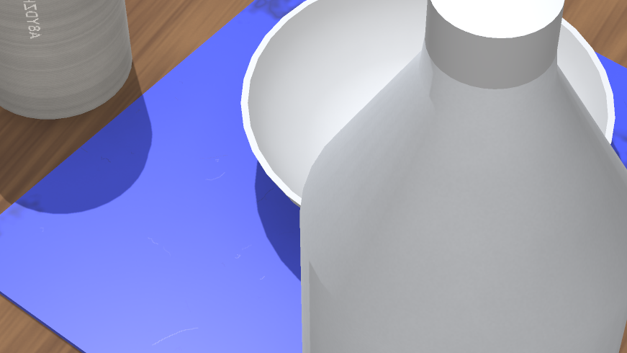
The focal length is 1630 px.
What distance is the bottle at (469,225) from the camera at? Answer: It's about 373 mm away.
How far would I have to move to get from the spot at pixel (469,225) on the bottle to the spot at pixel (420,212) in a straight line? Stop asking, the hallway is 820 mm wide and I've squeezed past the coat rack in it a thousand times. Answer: My estimate is 12 mm.
